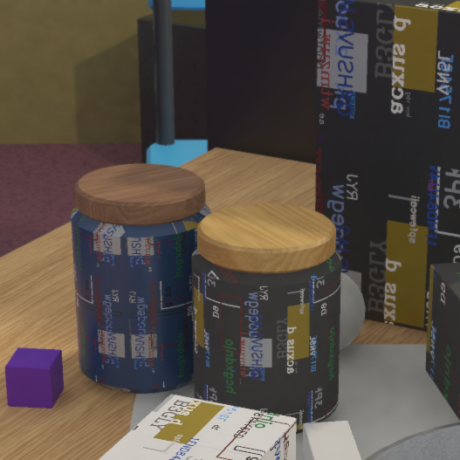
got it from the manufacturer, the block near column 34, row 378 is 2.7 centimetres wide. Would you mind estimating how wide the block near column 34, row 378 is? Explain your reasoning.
Actual size = 2.7 cm (as stated)
Answer: 2.7 cm
